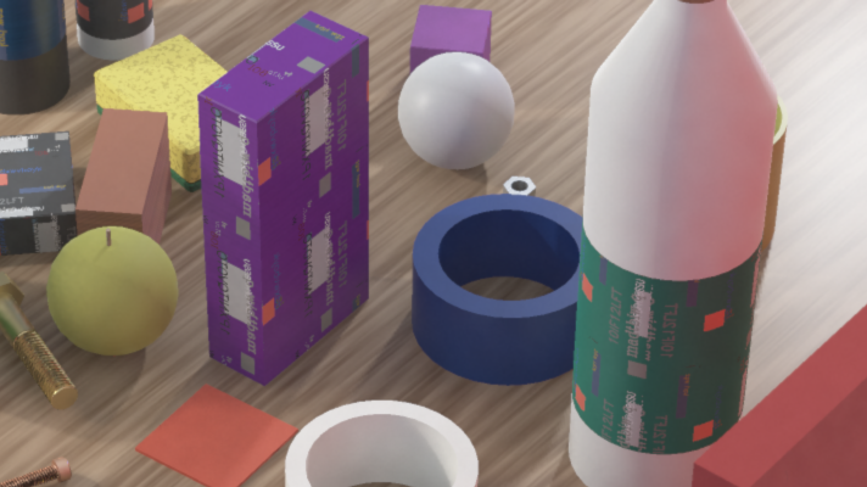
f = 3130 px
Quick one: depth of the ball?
1.76 metres.
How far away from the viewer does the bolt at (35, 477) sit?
1.61 metres.
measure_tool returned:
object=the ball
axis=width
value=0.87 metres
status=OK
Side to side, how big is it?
Roughly 0.06 metres. The 0.87 metres figure must have the wrong number or unit.
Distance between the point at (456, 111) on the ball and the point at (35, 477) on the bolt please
0.34 metres.
